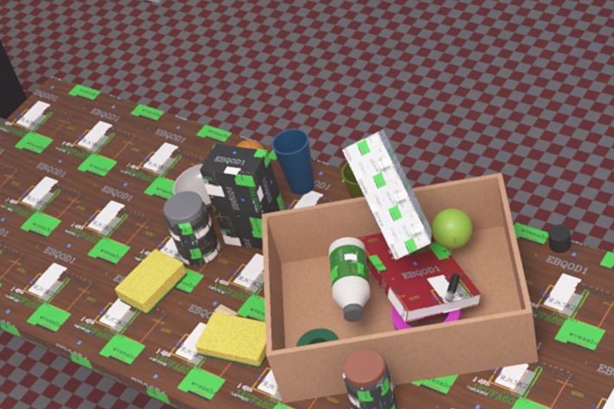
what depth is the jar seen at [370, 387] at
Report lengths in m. about 1.93 metres
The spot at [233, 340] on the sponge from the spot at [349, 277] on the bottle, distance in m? about 0.24 metres
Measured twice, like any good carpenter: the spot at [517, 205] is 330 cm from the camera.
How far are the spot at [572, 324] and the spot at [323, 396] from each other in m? about 0.41 metres
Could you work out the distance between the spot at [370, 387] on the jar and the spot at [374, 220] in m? about 0.37 metres
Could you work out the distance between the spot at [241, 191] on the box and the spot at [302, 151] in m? about 0.16 metres
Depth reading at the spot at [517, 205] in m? 3.3 metres
